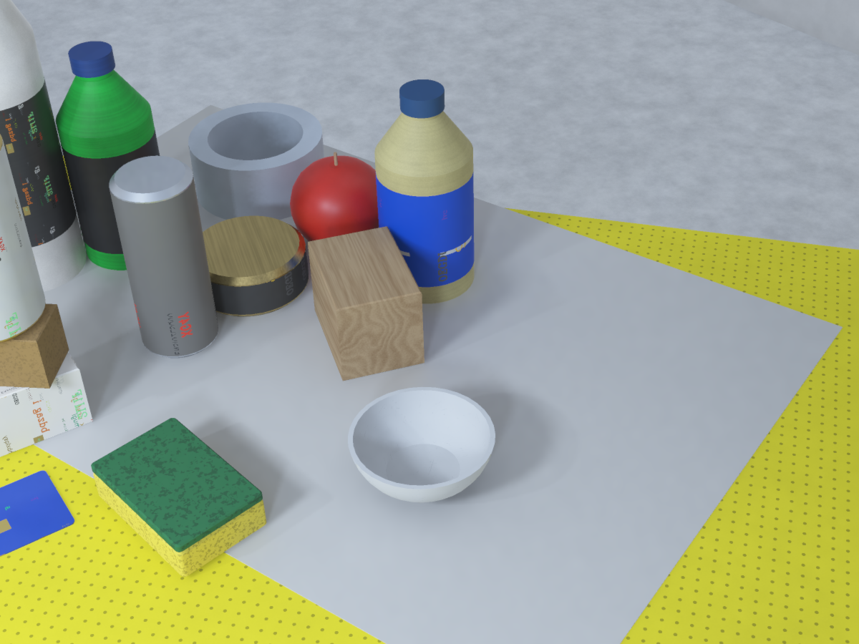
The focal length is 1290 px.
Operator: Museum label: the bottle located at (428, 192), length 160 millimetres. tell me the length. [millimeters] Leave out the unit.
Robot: 160
